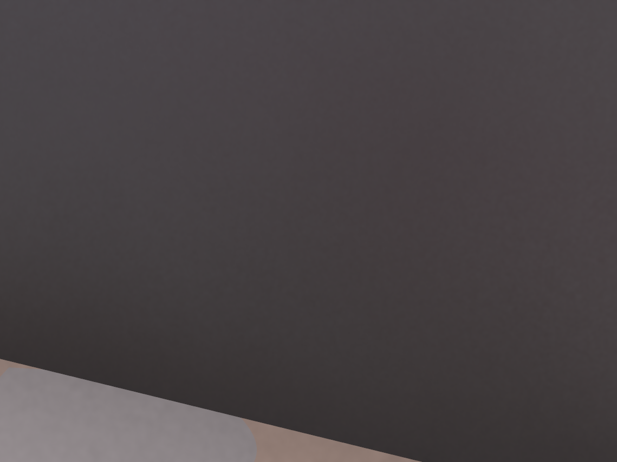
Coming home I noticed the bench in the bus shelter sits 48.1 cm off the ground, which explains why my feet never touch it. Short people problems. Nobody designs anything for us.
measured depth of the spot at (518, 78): 22.3 cm
